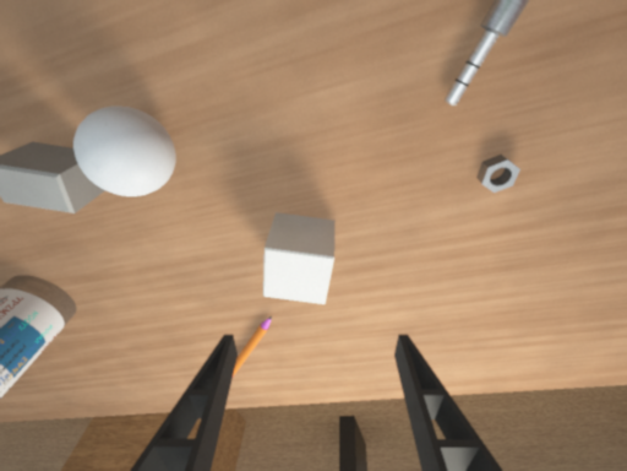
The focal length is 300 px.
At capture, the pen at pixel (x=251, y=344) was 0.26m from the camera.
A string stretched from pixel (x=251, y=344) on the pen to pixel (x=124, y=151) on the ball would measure 0.185m.
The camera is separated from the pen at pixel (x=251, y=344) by 0.26m.
